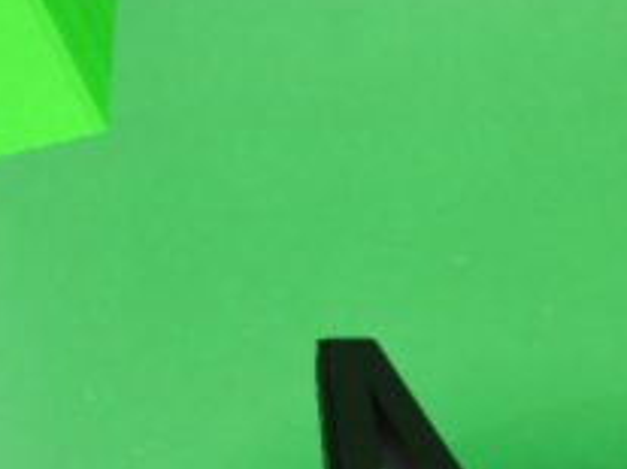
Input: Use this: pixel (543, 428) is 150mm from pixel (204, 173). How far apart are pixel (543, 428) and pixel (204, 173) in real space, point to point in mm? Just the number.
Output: 150
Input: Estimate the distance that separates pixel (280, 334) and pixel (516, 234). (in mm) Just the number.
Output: 67
